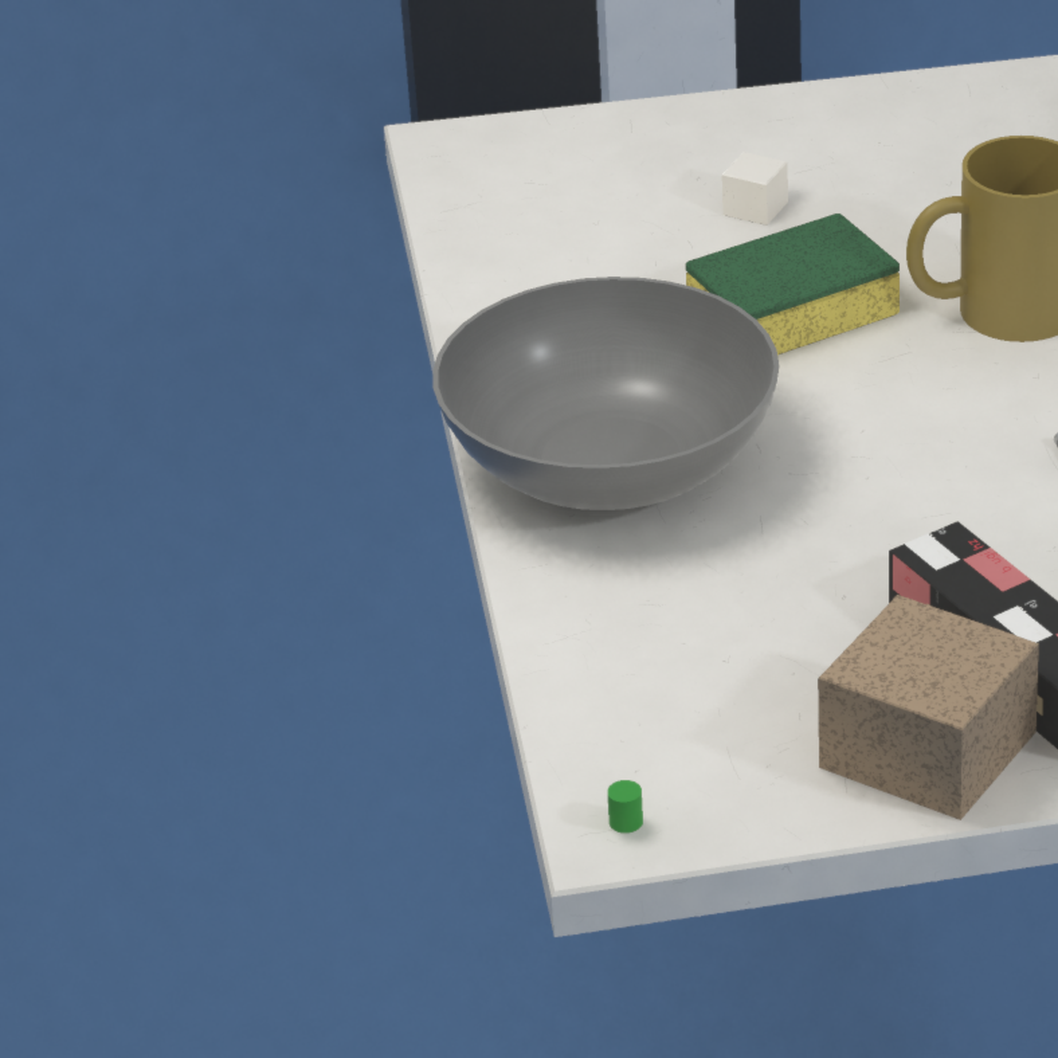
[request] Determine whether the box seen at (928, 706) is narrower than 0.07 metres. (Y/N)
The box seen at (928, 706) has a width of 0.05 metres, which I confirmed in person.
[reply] Y.
